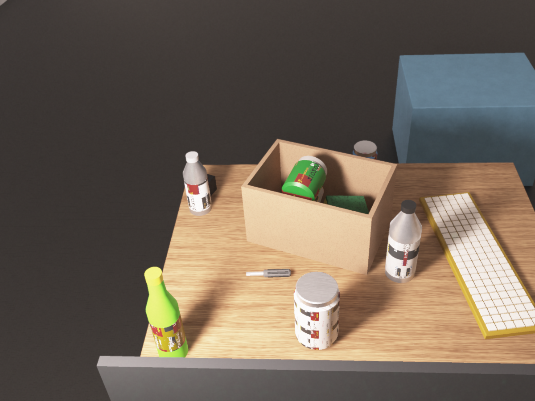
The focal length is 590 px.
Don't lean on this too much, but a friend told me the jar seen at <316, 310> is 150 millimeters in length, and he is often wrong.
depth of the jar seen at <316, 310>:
1087 millimeters.
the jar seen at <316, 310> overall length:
158 millimeters.
